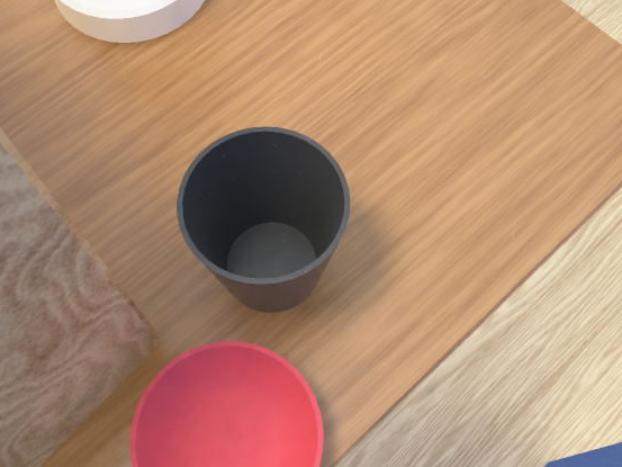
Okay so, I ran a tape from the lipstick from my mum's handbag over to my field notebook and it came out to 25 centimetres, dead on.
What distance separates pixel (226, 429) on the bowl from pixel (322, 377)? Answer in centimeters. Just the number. 6.5
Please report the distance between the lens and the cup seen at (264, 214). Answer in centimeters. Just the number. 45.9
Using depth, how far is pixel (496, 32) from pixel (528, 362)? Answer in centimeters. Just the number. 99.1
